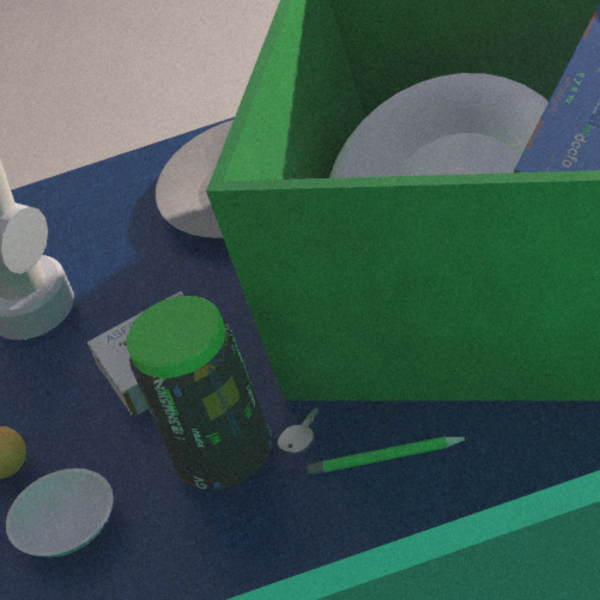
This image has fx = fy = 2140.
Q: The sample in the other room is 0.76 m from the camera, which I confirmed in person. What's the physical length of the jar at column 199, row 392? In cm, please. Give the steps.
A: Depth: about 156.6 cm
Endpoints: (161, 302), (237, 482)
Size in pixels = sqrt((237 - 161)^2 + (482 - 302)^2) = 195 px
Actual size = depth * size in pixels / focal length = 156.6 * 195 / 2140 = 14.3 cm
